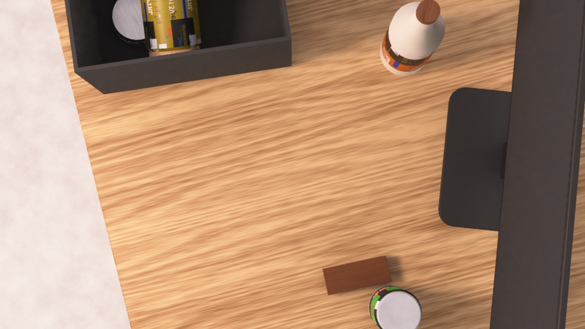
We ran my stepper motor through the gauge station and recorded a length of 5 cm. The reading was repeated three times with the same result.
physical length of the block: 10 cm.
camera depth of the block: 158 cm.
